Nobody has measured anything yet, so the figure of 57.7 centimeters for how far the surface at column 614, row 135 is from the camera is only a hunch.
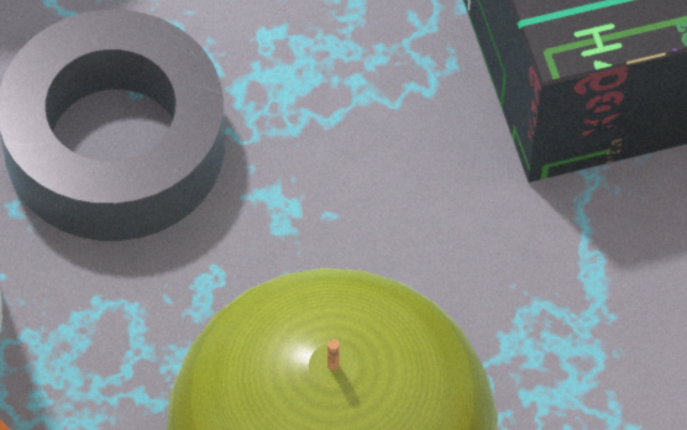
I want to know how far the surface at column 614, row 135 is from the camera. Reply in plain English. About 74 centimeters from the camera.
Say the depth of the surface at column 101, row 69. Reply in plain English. Looks like 75.3 centimeters.
